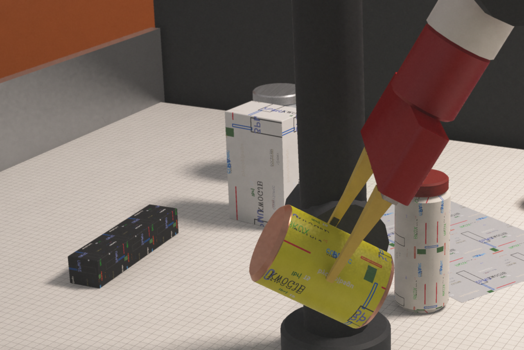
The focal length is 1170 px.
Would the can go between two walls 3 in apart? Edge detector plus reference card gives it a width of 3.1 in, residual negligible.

no

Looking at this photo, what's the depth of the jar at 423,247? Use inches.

54.3 in

